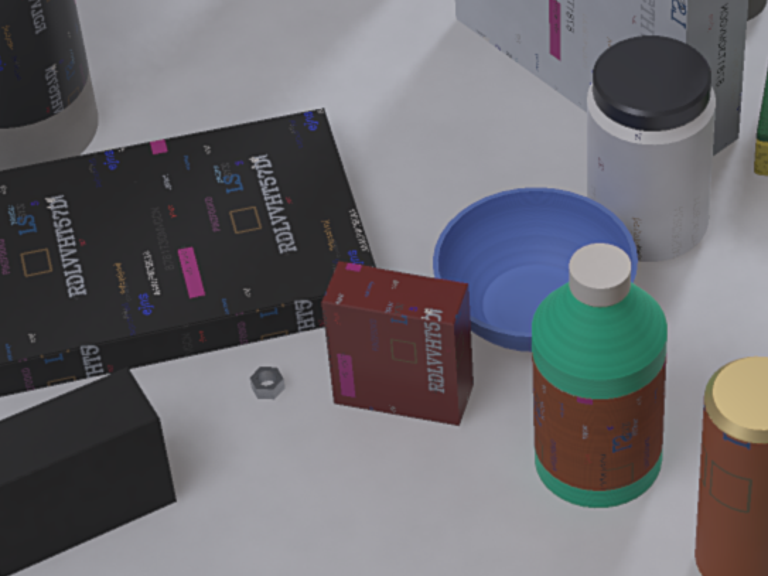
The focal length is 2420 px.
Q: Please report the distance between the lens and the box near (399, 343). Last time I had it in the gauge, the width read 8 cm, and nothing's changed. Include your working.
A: Real size ≈ 8.0 cm (your figure)
Endpoints: (325, 331), (472, 356)
Size in pixels = √((472 − 325)² + (356 − 331)²) = 149 px
Depth = focal length × real size ÷ size in pixels = 2420 × 8.0 ÷ 149 = 129.9 cm
